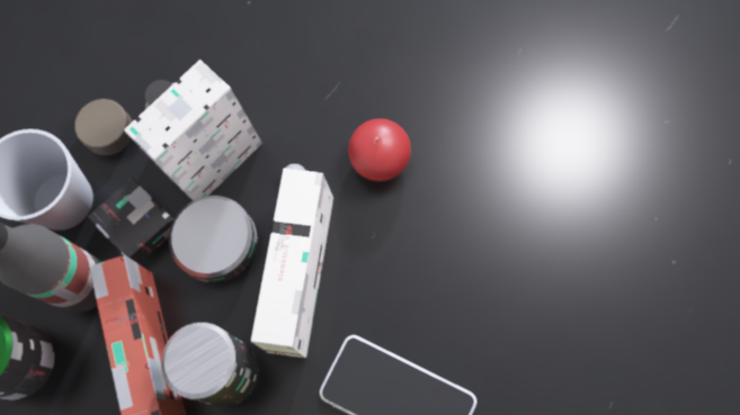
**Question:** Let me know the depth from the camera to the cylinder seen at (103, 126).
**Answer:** It's about 1059mm away.

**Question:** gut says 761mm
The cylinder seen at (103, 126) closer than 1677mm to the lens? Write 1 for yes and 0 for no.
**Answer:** 1

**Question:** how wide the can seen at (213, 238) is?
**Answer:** I'd put it at 89mm.

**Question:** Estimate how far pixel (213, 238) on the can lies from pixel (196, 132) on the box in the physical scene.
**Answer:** My estimate is 134mm.

